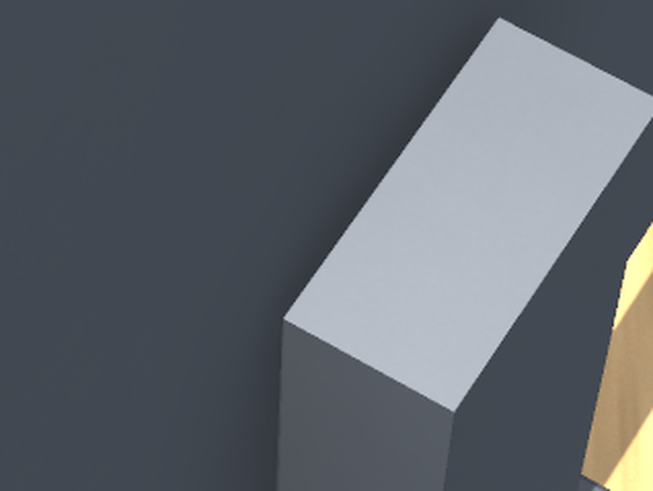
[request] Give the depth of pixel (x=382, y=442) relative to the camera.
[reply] Around 0.43 m.
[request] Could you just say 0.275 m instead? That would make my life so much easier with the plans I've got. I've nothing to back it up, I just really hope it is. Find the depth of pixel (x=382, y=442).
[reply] The depth is 0.43 m.
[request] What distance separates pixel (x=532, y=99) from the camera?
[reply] I'd estimate 0.437 m.
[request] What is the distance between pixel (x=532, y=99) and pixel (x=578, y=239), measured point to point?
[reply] Roughly 0.02 m in a straight line.
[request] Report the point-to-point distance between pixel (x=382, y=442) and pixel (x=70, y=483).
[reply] Approximately 0.065 m.
